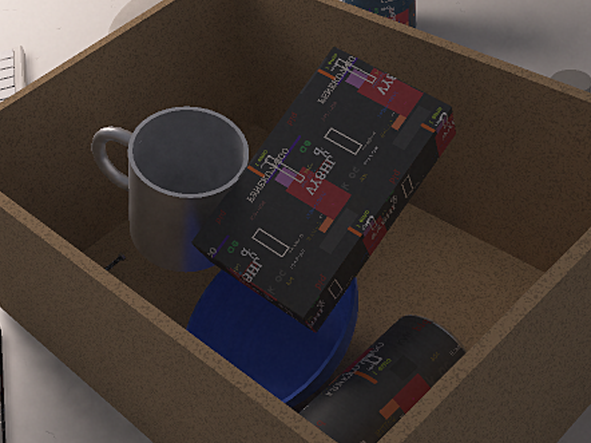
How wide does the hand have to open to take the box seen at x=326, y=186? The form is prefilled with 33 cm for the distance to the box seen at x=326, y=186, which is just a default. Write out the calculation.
Distance from the camera ≈ 63.3 cm
Endpoints: (266, 139), (390, 225)
Size in the image = √((390 - 266)² + (225 - 139)²) = 151 px
Focal length ≈ 970 px
Actual size = distance from the camera · size in the image / focal length = 63.3 · 151 / 970 = 9.9 cm
